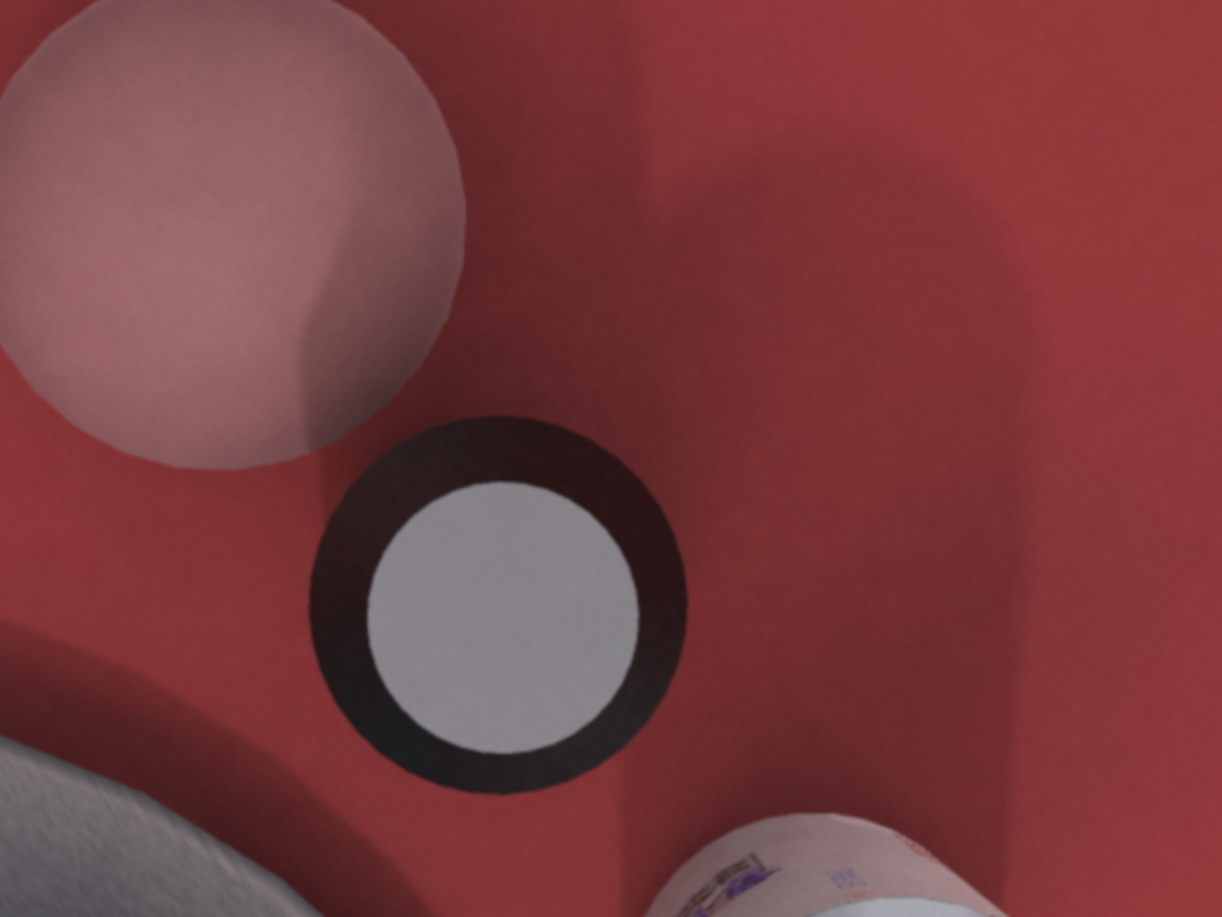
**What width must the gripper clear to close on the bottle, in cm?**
4.5 centimetres

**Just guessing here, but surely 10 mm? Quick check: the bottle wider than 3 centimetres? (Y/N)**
Y

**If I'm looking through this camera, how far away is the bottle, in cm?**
51.5 centimetres

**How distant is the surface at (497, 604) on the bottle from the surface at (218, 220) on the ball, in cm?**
9.6 centimetres

